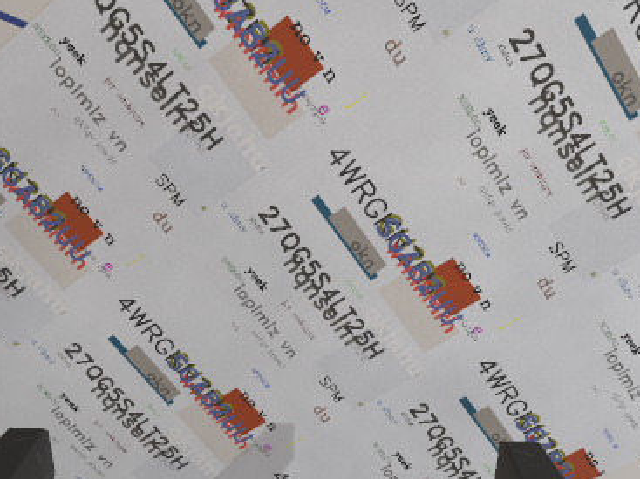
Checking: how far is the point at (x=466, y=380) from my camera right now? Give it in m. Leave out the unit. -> 0.19
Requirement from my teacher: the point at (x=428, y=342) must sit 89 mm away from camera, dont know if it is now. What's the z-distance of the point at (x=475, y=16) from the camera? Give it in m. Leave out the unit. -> 0.156
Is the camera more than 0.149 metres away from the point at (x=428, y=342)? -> yes
